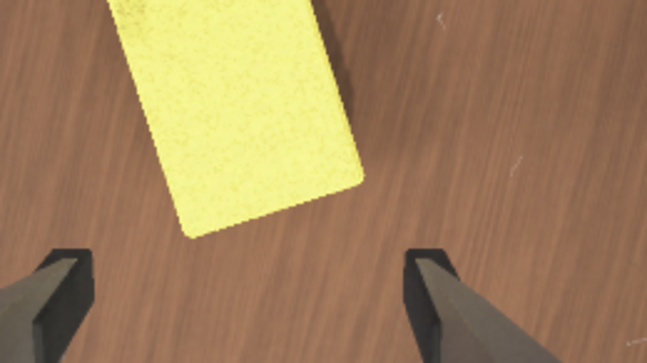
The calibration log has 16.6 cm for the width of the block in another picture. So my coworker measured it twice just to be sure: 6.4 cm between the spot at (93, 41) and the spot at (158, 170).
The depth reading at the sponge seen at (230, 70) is 26.3 cm.
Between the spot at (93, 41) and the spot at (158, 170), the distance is 6.4 cm.
